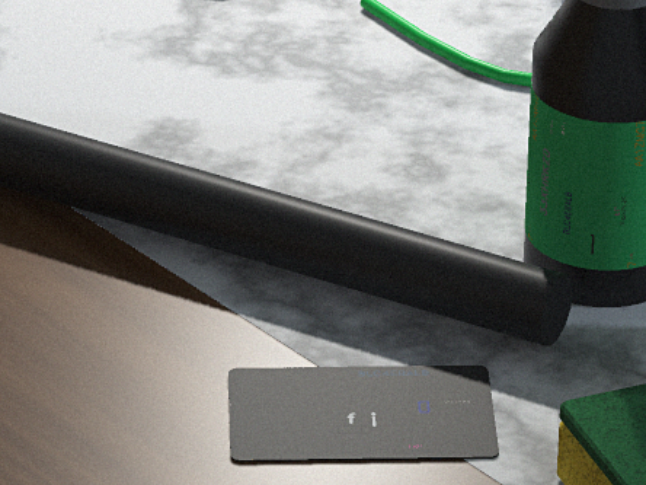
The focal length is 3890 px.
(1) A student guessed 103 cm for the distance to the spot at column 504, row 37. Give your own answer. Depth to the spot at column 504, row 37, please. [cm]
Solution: About 149 cm.
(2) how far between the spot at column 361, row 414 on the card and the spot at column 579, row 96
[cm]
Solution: About 13 cm.
